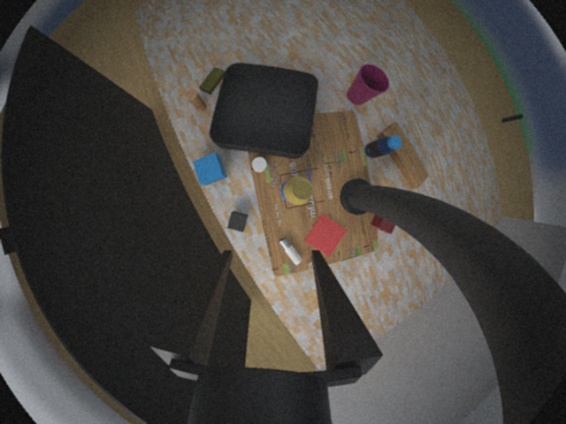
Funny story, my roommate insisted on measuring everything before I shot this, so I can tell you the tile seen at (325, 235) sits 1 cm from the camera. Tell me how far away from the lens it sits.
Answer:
Roughly 48.3 cm. The 1 cm figure must have the wrong number or unit.
